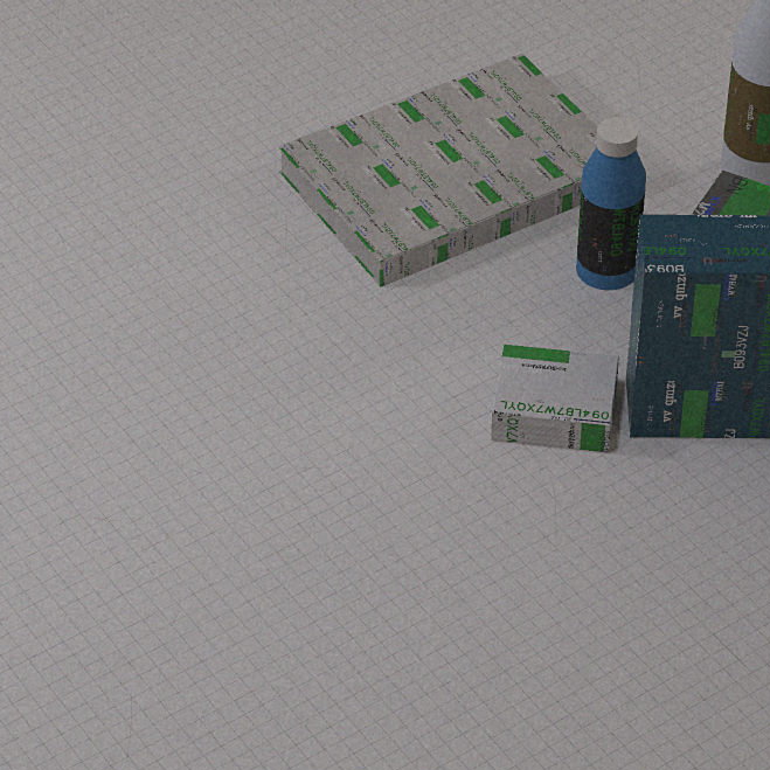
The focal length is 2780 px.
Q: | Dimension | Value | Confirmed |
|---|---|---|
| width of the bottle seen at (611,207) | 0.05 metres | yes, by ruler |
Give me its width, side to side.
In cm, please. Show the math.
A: Real span = 5.0 cm (as stated)
No estimate is needed, so the answer is 5.0 cm.
